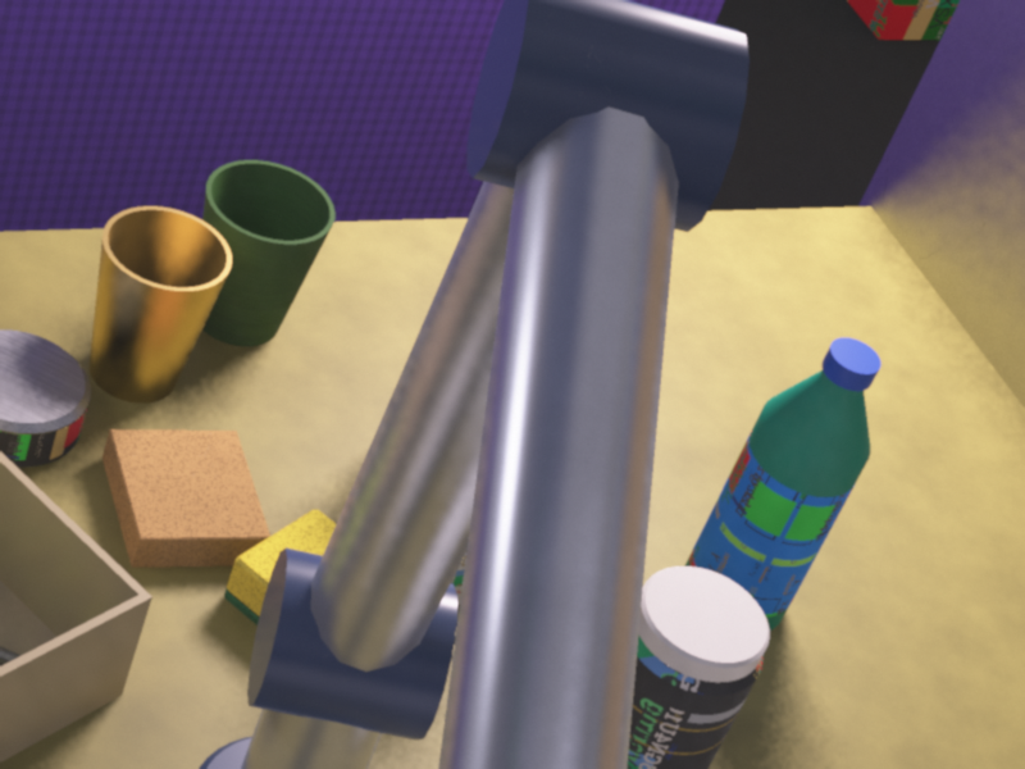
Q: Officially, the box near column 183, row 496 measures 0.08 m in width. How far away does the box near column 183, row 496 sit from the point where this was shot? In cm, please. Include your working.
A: Physical size = 8.0 cm, as given
Edge pixels: (113, 498), (257, 496)
Size in pixels = sqrt((257 - 113)^2 + (498 - 496)^2) = 144 px
Focal length ≈ 2510 px
Depth = focal length * physical size / size in pixels = 2510 * 8.0 / 144 = 139.4 cm
